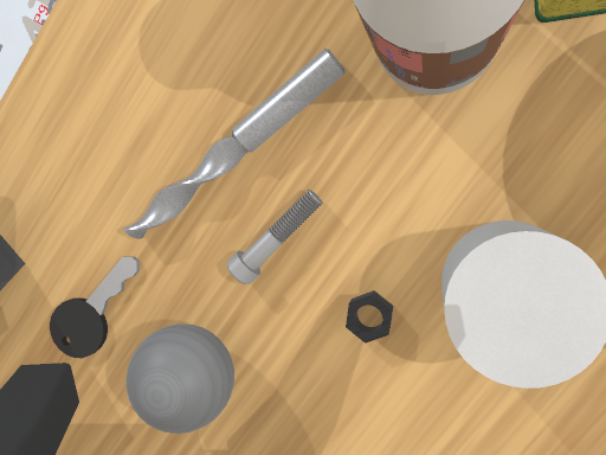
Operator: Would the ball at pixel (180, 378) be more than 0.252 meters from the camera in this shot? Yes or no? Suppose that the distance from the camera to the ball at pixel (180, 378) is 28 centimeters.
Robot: yes
